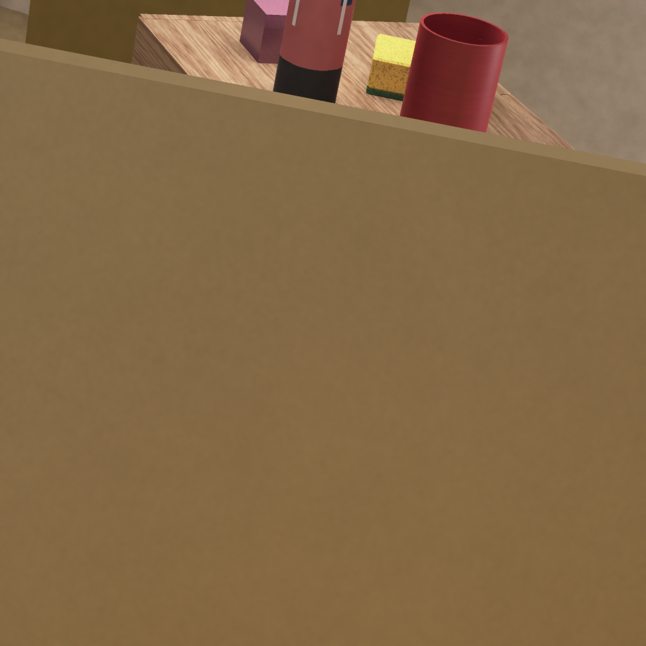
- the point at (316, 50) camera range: 1.81 m
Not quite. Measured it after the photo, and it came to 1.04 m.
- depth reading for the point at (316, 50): 1.04 m
